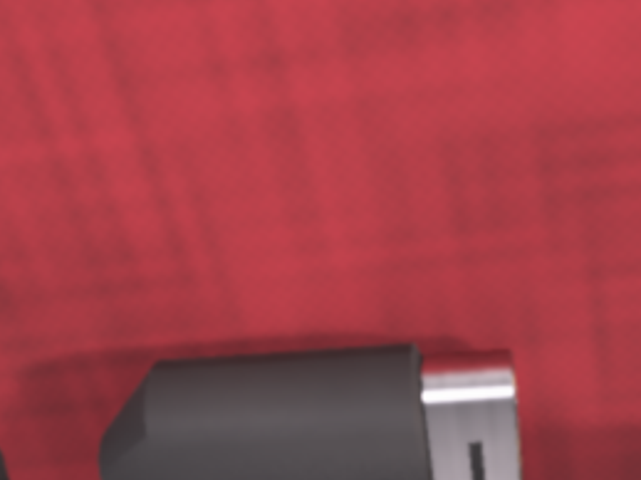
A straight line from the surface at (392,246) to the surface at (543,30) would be 2.2 centimetres long.
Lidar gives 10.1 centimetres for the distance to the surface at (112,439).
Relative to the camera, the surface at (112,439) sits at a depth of 10.1 centimetres.
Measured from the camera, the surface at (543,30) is 8.6 centimetres away.
